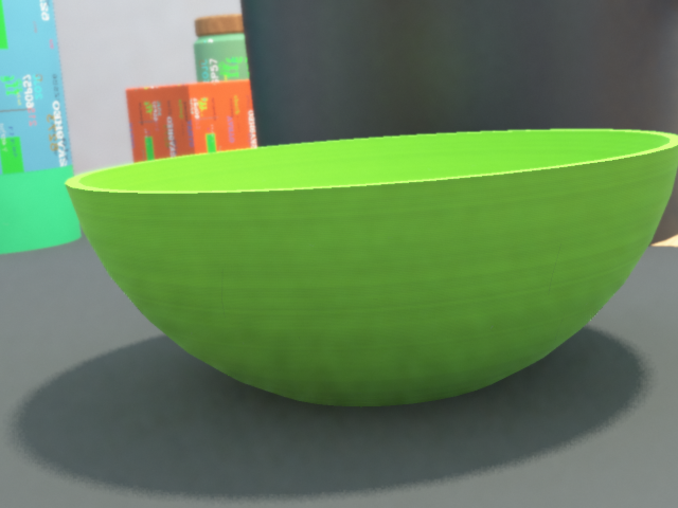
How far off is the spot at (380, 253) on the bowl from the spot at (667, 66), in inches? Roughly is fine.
roughly 10 inches
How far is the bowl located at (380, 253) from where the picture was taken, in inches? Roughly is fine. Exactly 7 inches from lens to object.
Based on your figure, 7 inches.
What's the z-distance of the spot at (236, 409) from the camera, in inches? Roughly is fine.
It's 9 inches away.
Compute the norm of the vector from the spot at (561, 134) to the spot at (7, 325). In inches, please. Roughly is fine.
I get 7 inches.
